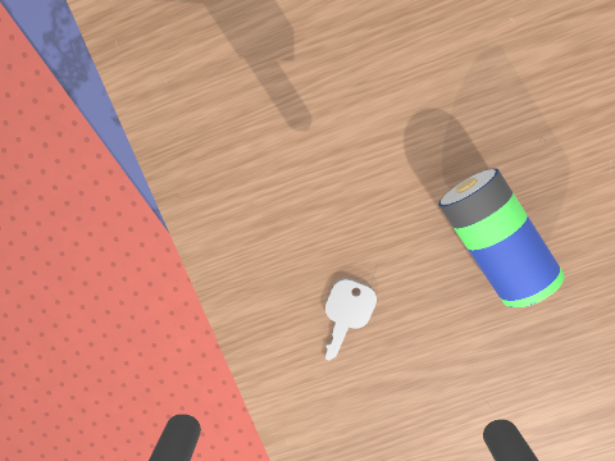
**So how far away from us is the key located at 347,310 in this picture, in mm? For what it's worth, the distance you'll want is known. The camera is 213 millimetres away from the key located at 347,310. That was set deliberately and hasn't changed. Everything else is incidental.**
213 millimetres

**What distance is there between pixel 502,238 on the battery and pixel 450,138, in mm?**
approximately 50 millimetres

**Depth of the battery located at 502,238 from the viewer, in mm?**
approximately 178 millimetres

